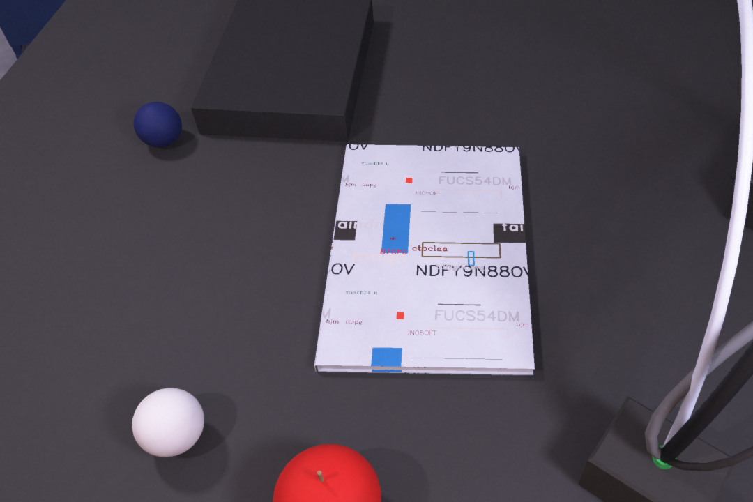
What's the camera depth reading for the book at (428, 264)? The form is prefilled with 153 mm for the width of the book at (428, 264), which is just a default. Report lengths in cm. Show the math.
Real span ~ 15.2 cm
Opposite edges: (329, 257), (527, 261)
Apparent span = sqrt((527 - 329)**2 + (261 - 257)**2) = 198 px
Focal length ~ 730 px
Depth = focal length * real span / apparent span = 730 * 15.2 / 198 = 56.0 cm
